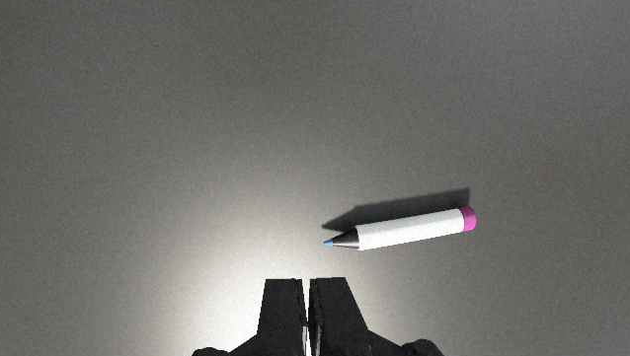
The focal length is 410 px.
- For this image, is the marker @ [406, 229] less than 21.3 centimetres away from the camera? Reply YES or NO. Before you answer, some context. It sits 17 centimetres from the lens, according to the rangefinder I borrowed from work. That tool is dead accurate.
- YES.
